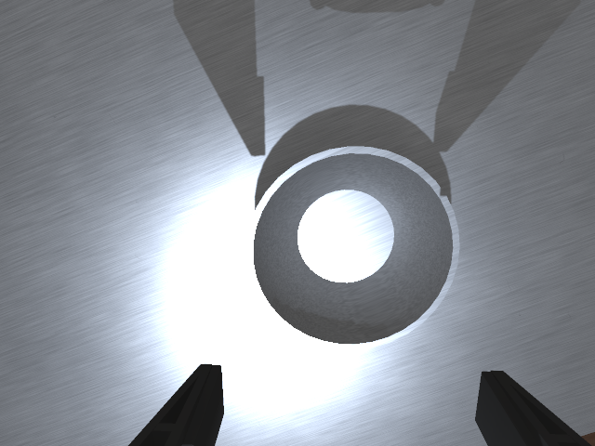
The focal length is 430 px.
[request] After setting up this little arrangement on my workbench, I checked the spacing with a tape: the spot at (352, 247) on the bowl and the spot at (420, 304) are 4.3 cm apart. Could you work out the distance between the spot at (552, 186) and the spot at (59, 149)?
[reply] 24.7 cm
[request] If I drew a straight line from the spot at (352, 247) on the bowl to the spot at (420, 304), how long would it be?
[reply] 4.3 cm
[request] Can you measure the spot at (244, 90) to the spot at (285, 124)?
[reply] 2.5 cm
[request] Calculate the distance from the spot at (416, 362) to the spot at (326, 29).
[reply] 18.2 cm
